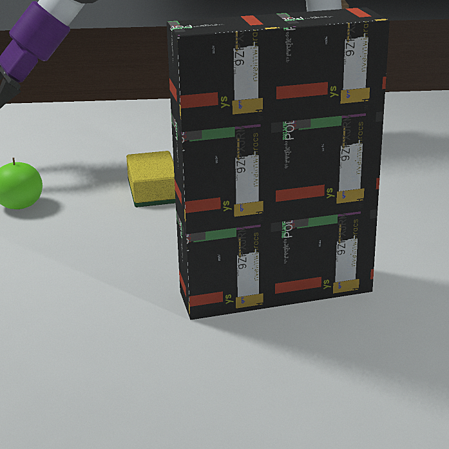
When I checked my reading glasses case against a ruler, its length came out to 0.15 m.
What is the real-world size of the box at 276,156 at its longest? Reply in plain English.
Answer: The span of the box at 276,156 along its longest direction is 0.309 m.
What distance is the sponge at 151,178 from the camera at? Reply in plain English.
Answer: The sponge at 151,178 has a depth from the camera of 1.115 m.
